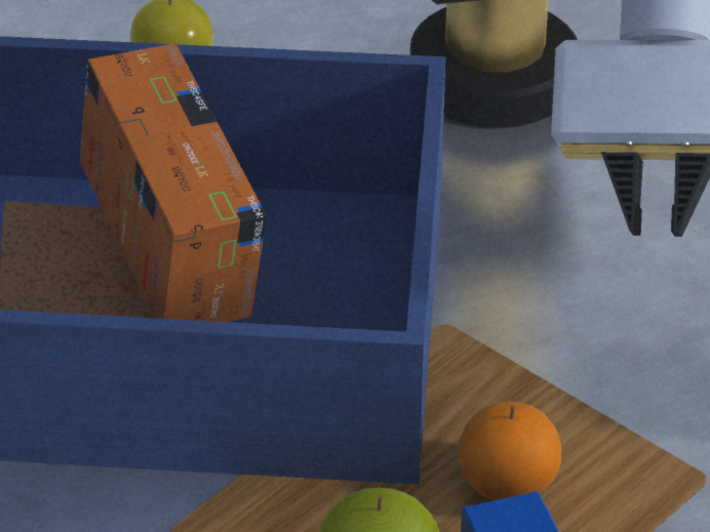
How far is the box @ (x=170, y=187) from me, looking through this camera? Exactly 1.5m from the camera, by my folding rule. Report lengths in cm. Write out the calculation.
Depth ~ 150.0 cm (from the question)
There's nothing to calculate: the depth is 150.0 cm.
